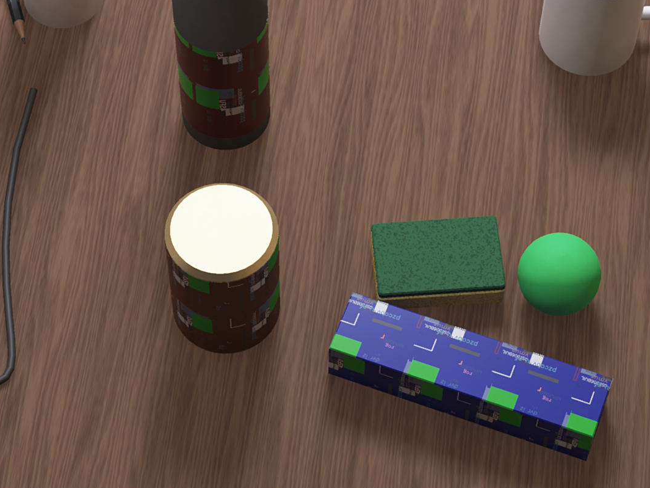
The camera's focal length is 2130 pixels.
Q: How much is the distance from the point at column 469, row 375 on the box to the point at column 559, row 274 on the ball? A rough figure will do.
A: 9 cm
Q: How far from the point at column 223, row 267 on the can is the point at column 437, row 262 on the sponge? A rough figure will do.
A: 17 cm
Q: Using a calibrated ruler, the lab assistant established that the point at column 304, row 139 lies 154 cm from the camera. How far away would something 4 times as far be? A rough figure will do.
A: 616 cm
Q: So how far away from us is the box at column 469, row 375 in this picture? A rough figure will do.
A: 140 cm
